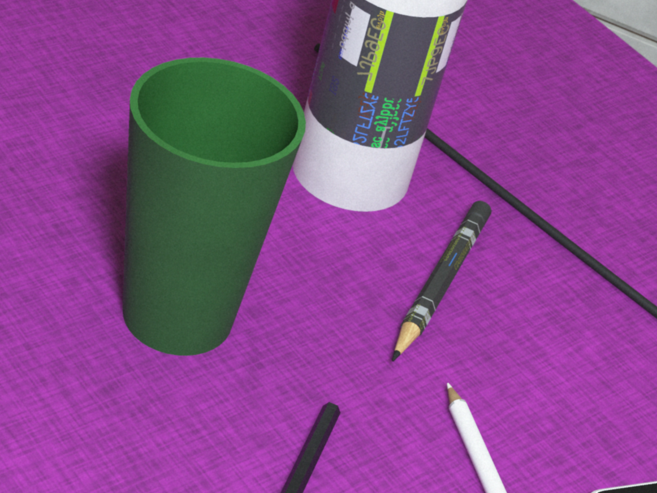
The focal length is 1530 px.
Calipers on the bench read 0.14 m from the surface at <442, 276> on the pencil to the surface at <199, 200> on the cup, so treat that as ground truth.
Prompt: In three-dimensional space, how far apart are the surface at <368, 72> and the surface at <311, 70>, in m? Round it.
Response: 0.12

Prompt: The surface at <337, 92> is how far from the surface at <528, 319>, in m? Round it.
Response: 0.12

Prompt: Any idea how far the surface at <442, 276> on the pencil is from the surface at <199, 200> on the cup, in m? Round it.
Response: 0.14

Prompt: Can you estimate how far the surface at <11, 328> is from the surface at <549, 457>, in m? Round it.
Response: 0.2

